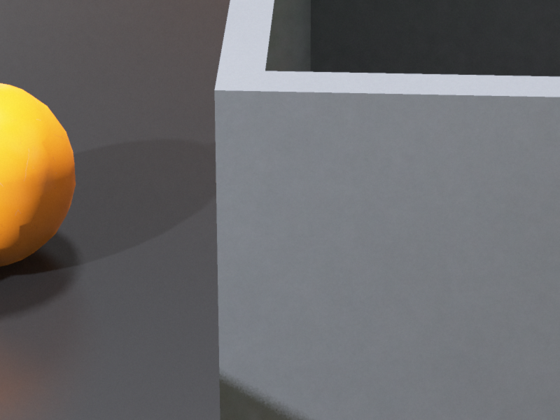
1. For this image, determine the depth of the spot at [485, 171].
about 39.9 cm
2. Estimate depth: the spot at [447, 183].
about 40 cm
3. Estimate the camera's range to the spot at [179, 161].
about 85 cm
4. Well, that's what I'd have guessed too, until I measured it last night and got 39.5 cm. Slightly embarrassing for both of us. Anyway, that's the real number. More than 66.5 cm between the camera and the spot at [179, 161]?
no
